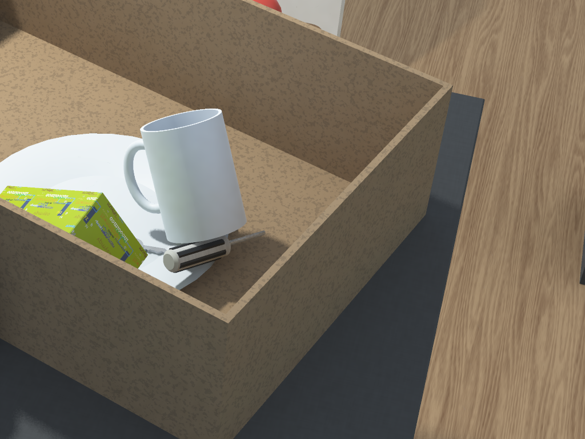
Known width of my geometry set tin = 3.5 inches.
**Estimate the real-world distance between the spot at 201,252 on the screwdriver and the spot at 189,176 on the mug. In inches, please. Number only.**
3

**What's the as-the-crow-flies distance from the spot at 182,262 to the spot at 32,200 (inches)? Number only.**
6.1

